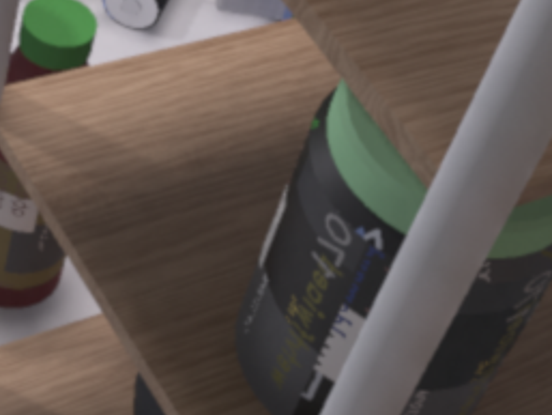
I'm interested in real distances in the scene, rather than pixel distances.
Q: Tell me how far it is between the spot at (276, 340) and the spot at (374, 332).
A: The distance from the spot at (276, 340) to the spot at (374, 332) is 11.2 centimeters.
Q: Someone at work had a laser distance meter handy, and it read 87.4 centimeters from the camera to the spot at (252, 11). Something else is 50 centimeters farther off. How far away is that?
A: That would be 137.4 centimeters.
